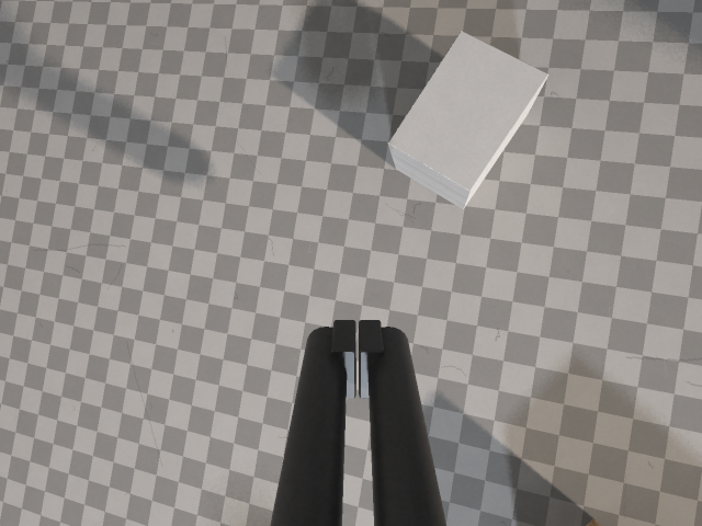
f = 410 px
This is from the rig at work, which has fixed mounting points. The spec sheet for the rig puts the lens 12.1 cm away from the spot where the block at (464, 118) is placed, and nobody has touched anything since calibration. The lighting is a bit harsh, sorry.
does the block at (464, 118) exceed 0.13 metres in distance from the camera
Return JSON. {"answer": false}
